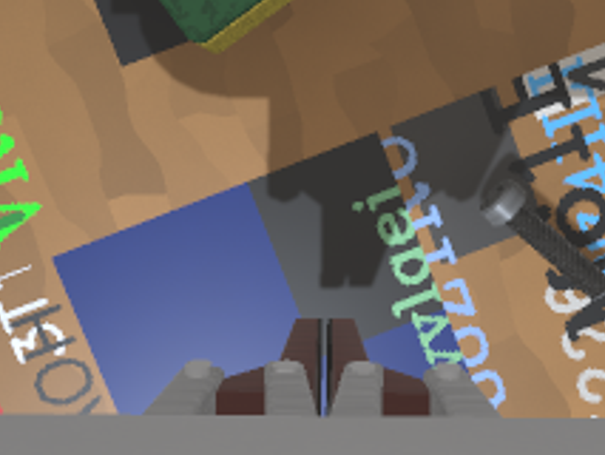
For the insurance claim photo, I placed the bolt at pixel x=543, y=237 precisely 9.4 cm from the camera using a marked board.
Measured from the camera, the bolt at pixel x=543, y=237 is 9.4 cm away.
